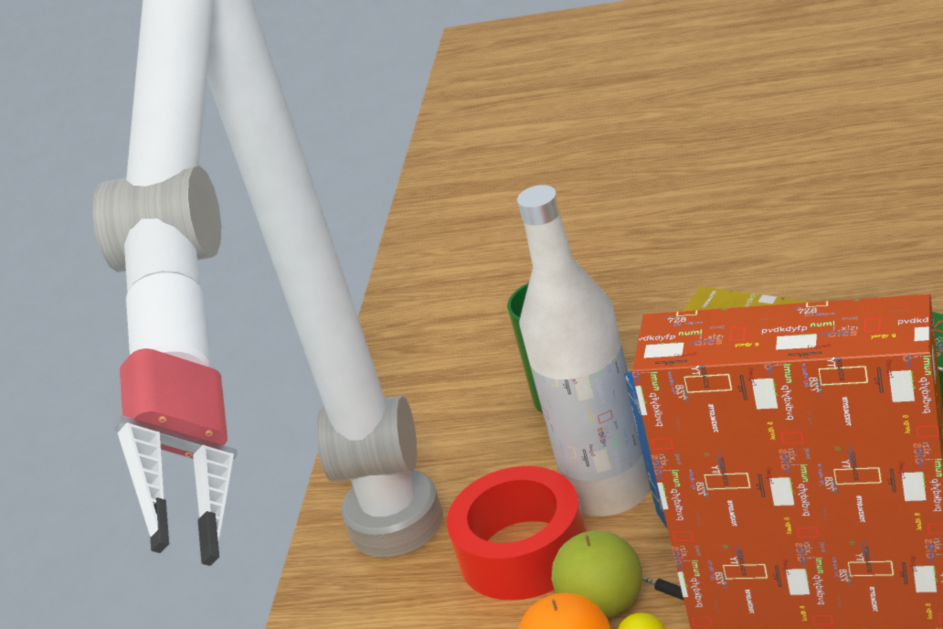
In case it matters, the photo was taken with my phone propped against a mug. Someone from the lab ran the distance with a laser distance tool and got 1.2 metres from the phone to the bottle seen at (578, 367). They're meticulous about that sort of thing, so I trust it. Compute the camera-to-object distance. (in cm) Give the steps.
Distance from the camera ~ 120.0 cm, as given
No estimate is needed, so the answer is 120.0 cm.
